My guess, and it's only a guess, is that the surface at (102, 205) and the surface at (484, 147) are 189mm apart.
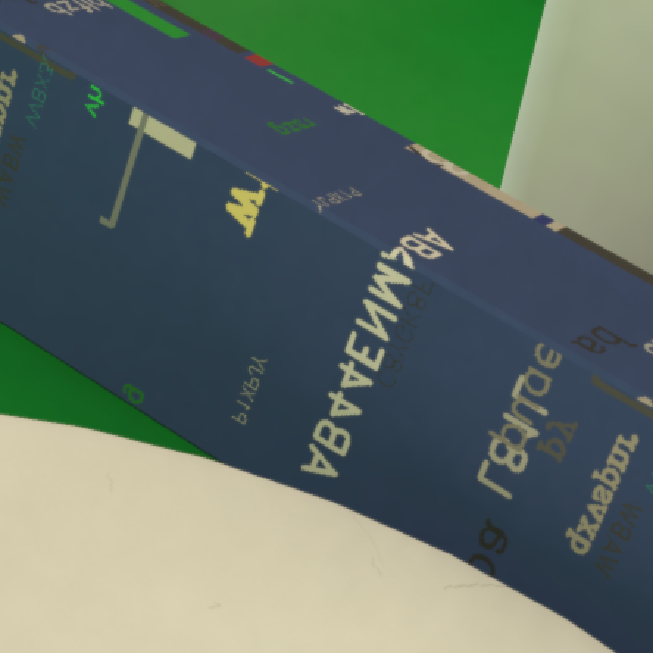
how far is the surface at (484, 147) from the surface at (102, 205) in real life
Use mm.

roughly 163mm

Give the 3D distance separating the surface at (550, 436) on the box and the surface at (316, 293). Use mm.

roughly 38mm

